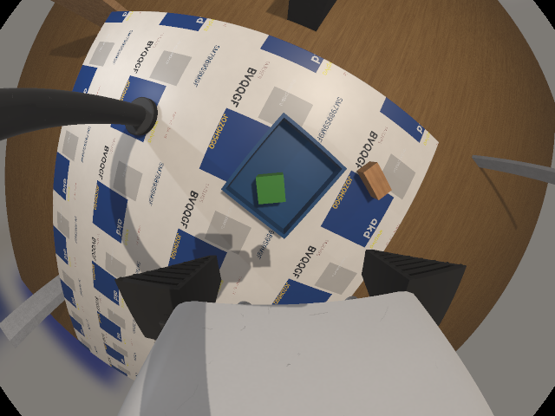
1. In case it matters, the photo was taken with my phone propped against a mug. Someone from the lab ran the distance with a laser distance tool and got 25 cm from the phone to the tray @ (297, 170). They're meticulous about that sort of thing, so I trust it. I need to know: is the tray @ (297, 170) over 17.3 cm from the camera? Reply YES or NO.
YES
